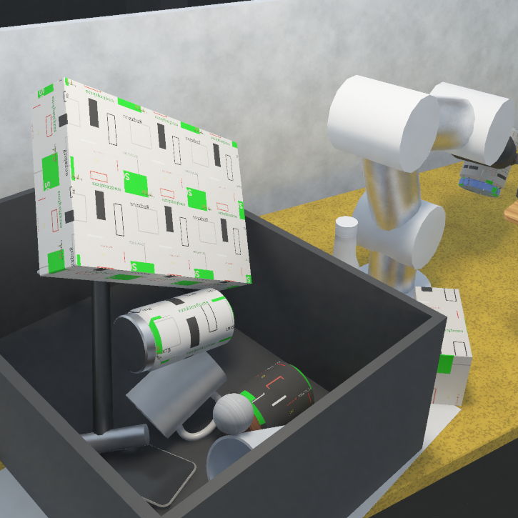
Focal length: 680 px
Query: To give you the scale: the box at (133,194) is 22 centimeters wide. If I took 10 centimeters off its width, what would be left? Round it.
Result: 12 centimeters
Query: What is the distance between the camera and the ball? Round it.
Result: 74 centimeters
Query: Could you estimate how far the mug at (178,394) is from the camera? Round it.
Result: 91 centimeters
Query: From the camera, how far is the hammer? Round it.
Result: 94 centimeters
